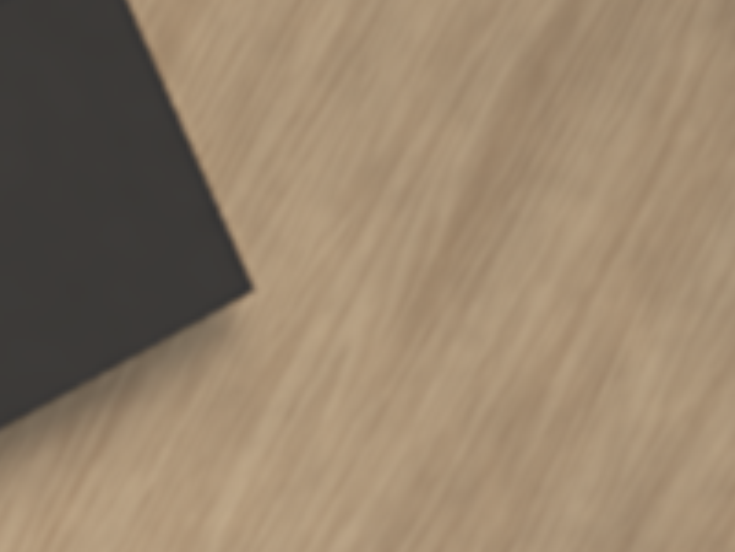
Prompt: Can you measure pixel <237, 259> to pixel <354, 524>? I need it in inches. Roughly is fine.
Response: 4 inches

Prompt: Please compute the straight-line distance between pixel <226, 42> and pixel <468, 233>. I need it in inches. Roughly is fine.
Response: 4 inches

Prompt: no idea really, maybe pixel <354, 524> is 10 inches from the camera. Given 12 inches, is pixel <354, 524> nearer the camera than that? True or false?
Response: false

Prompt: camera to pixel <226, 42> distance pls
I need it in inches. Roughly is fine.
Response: 13 inches

